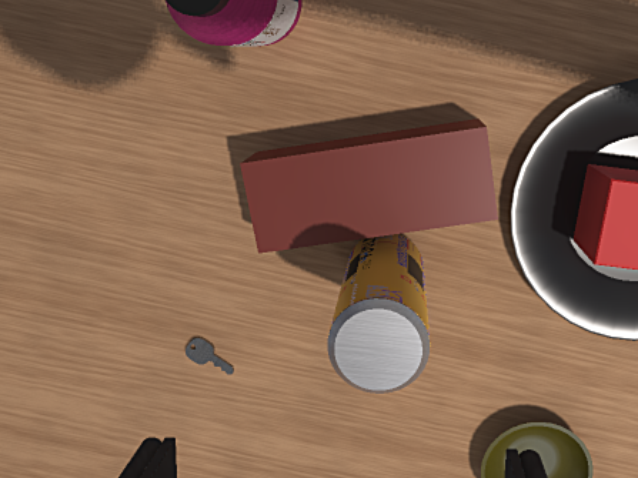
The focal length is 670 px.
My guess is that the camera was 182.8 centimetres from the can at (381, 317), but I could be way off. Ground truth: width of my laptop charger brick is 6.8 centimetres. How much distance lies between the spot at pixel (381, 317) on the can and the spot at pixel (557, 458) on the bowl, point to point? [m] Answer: About 0.245 m, straight-line.
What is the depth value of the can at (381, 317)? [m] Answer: It's about 0.338 m away.
